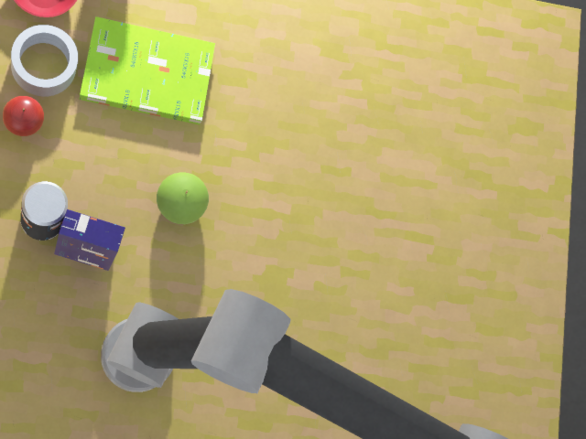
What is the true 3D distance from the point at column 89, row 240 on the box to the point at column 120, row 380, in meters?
A string stretched from the point at column 89, row 240 on the box to the point at column 120, row 380 would measure 0.24 m.
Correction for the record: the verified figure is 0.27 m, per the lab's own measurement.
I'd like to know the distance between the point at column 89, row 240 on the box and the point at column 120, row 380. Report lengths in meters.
As the crow flies, the point at column 89, row 240 on the box to the point at column 120, row 380 is 0.27 m.
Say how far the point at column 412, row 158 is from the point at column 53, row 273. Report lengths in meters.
From the point at column 412, row 158 to the point at column 53, row 273 it is 0.71 m.
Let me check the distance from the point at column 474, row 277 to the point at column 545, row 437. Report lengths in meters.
Measured in 3D, the distance from the point at column 474, row 277 to the point at column 545, row 437 is 0.33 m.
